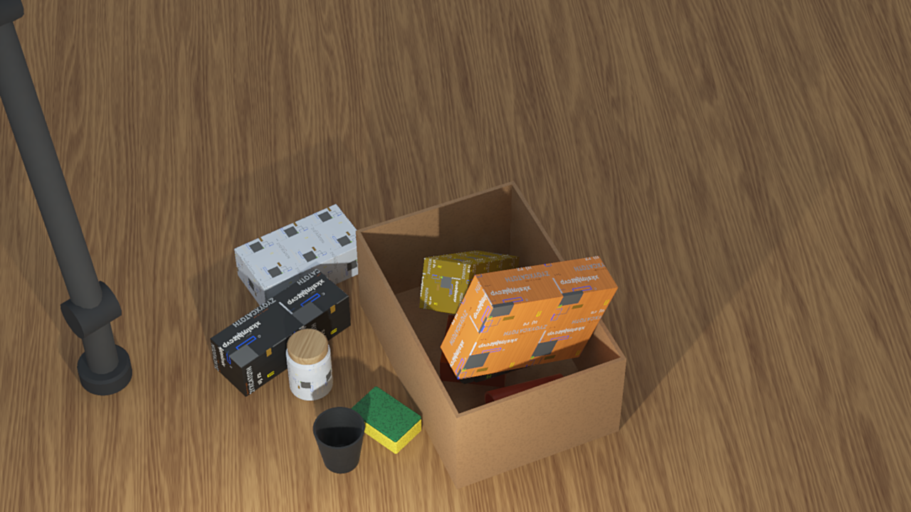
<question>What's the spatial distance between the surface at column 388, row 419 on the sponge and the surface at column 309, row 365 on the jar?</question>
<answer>0.14 m.</answer>
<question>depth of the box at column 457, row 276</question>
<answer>2.68 m.</answer>
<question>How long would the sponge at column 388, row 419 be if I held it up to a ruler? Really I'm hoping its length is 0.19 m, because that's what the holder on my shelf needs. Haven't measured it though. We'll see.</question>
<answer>0.1 m.</answer>
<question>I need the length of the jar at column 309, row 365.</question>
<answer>0.11 m.</answer>
